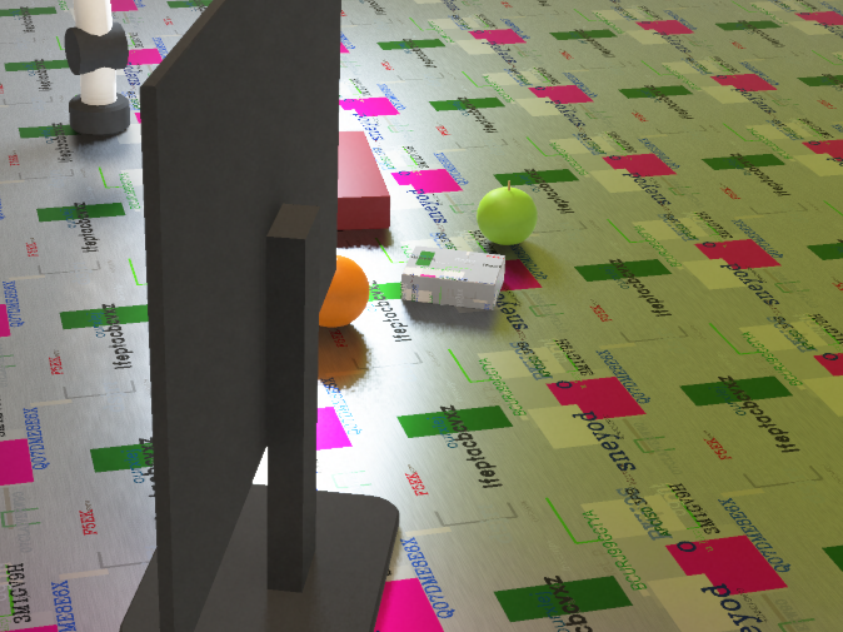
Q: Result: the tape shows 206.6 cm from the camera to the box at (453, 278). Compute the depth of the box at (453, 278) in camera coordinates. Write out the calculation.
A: Distance = 206.6 cm (given)
So the depth is 206.6 cm.
